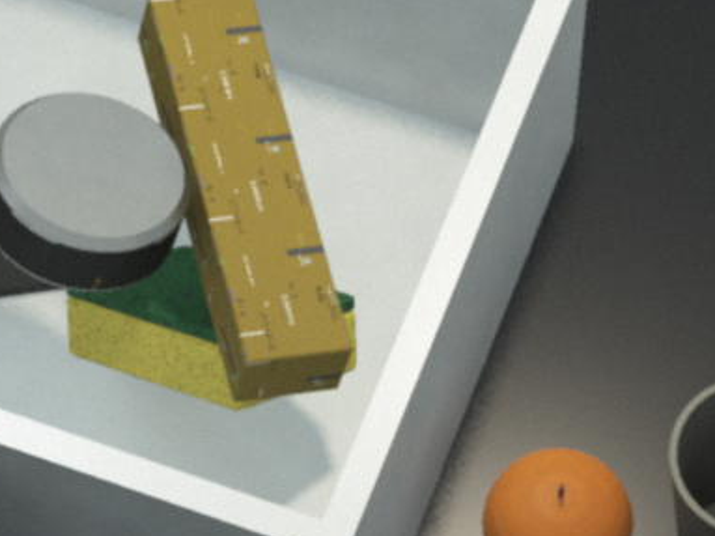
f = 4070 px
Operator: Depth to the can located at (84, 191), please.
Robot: 5.5 feet
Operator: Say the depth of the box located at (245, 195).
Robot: 5.5 feet
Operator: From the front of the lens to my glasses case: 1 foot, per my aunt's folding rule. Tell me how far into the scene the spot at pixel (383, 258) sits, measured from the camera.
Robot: 6 feet
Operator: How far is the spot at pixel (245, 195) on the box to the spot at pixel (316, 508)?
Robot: 0.6 feet
